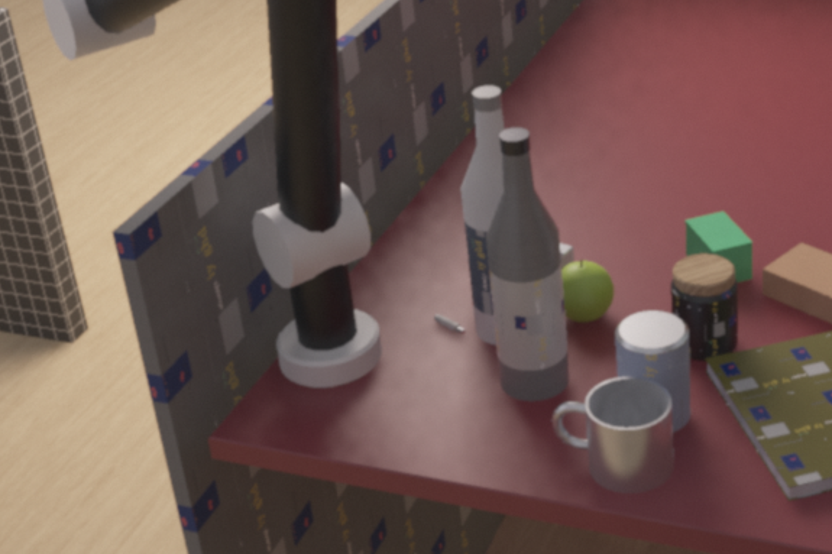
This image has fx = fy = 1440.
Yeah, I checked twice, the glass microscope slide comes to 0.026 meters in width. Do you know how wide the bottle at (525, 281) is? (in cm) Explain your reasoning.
Depth ≈ 148.4 cm
Edges: (490, 266), (560, 261)
Size in pixels = sqrt((560 - 490)^2 + (266 - 261)^2) = 70 px
Actual size = depth * size in pixels / focal length = 148.4 * 70 / 1440 = 7.2 cm
